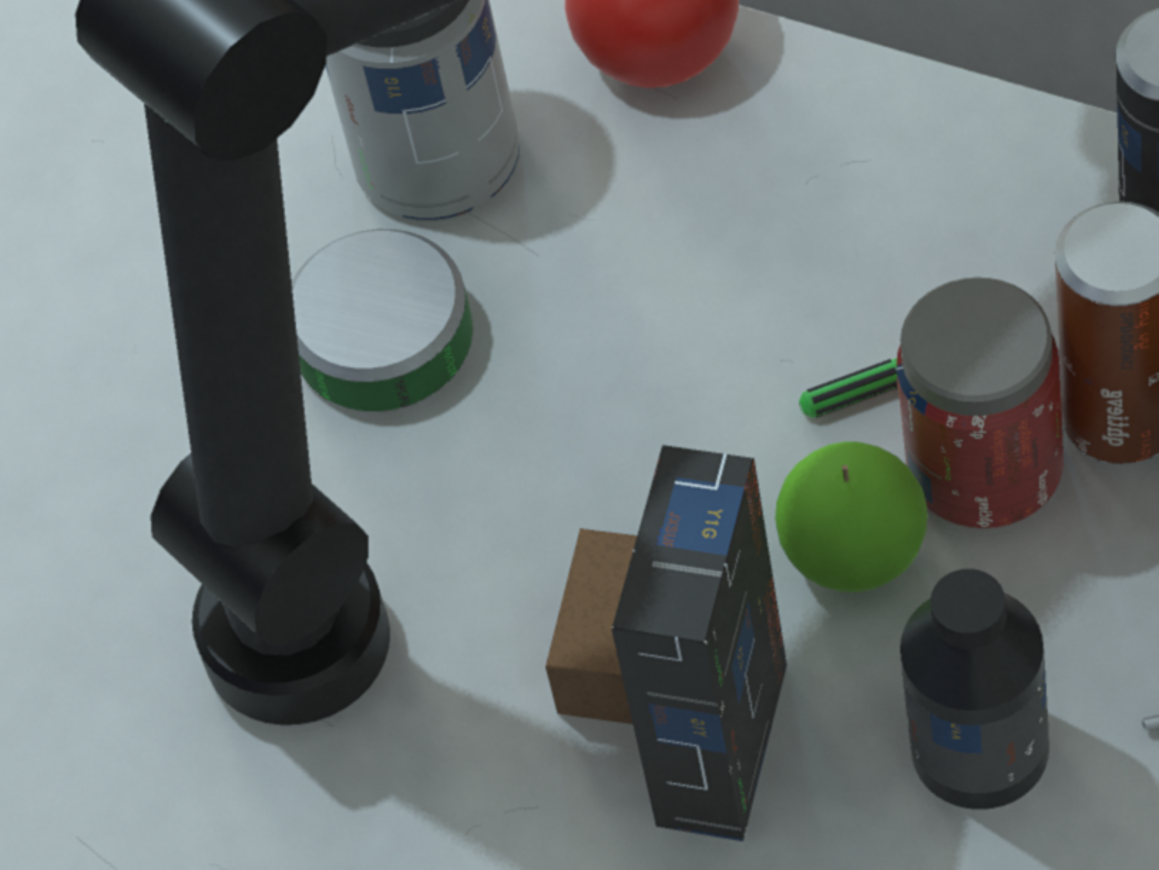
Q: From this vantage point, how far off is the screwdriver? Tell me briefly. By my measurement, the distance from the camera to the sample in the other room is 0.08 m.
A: 1.86 m.
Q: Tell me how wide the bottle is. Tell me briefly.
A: I'd put it at 0.06 m.
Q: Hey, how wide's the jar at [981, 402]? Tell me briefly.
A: 0.07 m
